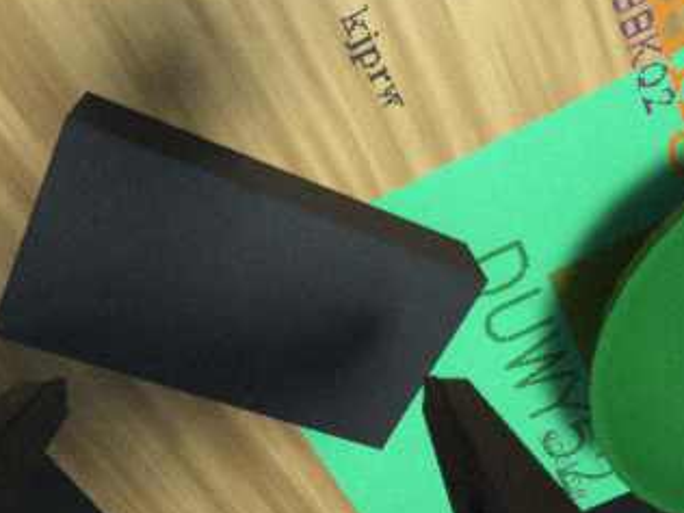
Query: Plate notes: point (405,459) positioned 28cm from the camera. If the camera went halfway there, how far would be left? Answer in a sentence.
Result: That comes to 14cm.
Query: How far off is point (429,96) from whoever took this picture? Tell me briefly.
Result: 20.6cm.
